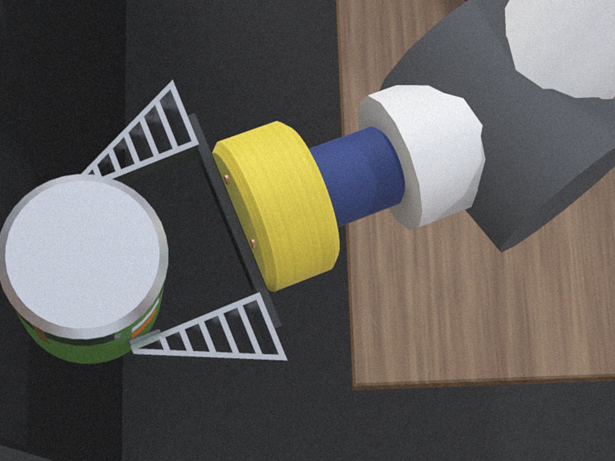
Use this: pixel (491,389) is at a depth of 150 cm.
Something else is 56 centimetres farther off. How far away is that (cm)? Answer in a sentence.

That comes to 206 centimetres.

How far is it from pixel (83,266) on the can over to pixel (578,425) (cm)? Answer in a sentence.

I get 116.4 centimetres.

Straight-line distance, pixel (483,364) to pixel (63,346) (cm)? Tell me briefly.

Straight line: 37.5 centimetres.

